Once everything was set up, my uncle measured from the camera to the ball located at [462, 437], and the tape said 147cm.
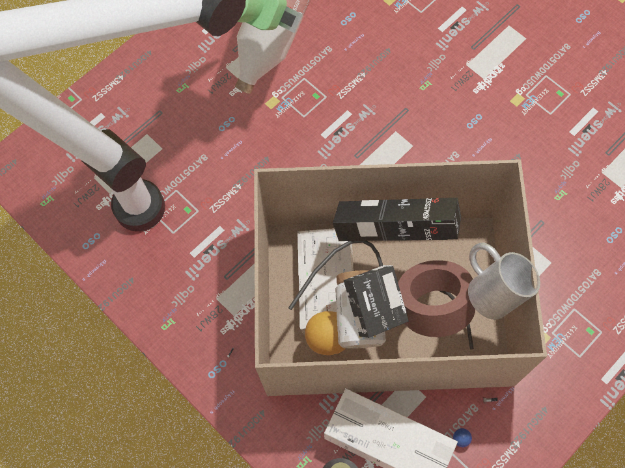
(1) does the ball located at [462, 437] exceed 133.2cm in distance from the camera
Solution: Yes
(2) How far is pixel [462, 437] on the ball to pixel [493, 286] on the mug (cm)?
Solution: I get 31.5cm.
